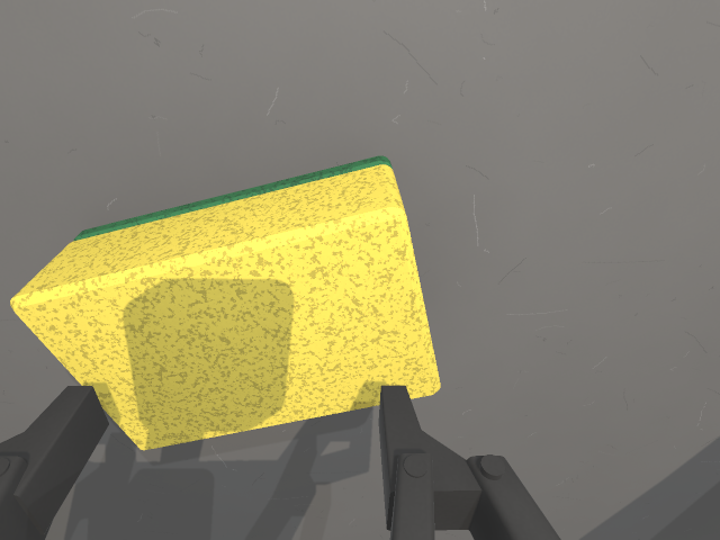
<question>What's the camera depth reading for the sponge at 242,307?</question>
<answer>Maybe 10.2 centimeters.</answer>
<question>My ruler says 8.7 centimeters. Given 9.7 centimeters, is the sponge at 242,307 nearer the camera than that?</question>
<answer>yes</answer>
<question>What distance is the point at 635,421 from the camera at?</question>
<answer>Depth: 16.5 centimeters.</answer>
